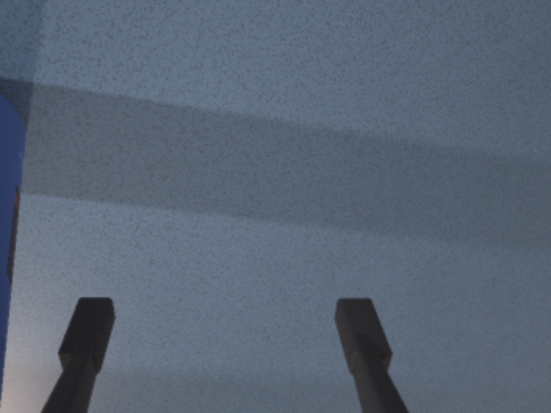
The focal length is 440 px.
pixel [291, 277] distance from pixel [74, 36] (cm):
21
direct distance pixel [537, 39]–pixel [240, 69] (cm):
20
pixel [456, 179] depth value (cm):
33
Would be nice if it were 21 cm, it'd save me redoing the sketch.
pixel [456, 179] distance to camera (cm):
33
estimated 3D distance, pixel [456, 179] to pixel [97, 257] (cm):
25
